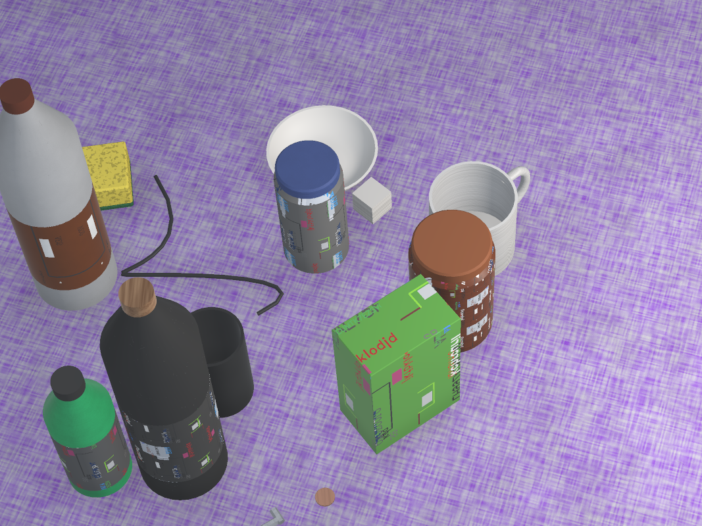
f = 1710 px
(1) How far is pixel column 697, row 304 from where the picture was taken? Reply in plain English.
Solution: Roughly 5.8 ft from the viewpoint.
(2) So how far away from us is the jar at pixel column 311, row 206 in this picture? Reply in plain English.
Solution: Somewhere near 5.6 ft.
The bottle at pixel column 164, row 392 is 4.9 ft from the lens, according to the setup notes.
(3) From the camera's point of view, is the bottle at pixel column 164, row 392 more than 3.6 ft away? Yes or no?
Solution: yes
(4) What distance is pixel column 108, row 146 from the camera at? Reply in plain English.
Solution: Depth: 6.1 ft.
